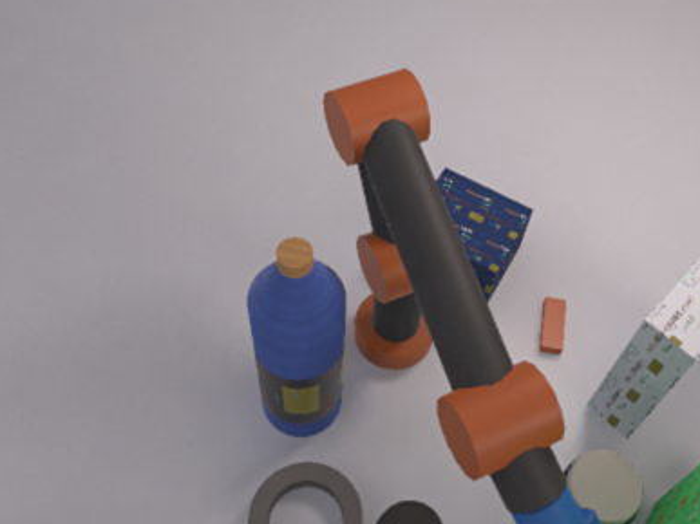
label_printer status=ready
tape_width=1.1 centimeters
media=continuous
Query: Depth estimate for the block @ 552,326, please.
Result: 101.5 centimeters
